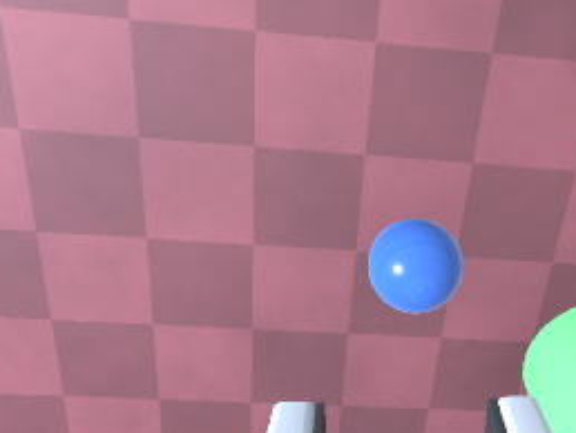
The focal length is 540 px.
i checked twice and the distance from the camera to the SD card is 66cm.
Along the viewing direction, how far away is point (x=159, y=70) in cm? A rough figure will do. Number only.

22

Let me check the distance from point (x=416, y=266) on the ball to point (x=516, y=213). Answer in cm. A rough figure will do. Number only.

6

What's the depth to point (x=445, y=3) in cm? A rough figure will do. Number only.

20

